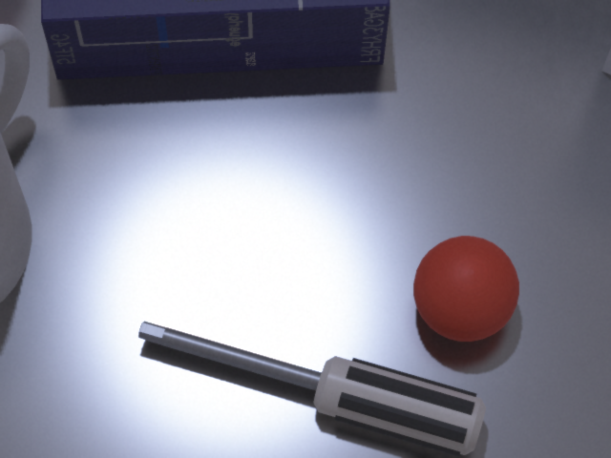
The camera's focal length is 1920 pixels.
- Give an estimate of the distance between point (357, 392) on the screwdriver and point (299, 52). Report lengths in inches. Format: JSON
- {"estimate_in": 6}
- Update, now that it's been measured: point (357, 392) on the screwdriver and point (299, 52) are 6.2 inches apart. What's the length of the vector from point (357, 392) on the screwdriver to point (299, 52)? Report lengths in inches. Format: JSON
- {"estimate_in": 6.2}
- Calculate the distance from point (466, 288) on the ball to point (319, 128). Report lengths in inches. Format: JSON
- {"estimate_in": 4.5}
